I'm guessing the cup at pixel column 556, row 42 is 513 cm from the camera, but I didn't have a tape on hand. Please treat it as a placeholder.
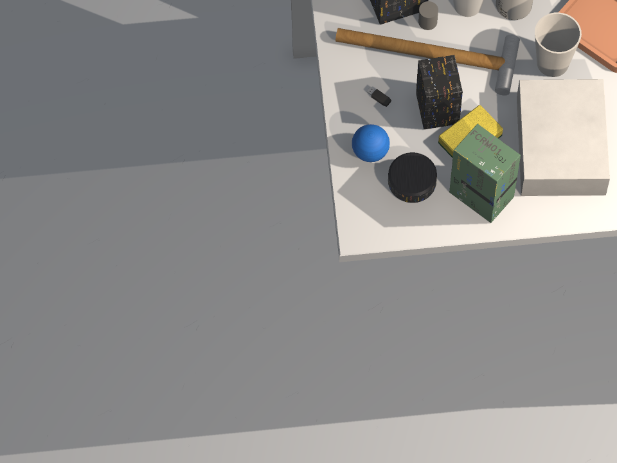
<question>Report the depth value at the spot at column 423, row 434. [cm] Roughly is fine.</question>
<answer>501 cm</answer>
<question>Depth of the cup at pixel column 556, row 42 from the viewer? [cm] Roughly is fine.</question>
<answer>429 cm</answer>
